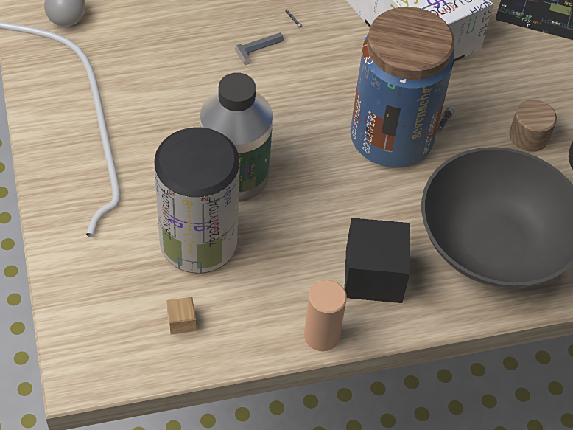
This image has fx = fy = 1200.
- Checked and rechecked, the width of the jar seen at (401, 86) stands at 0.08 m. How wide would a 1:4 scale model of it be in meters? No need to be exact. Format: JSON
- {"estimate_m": 0.02}
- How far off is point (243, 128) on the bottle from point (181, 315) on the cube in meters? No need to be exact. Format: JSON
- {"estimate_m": 0.17}
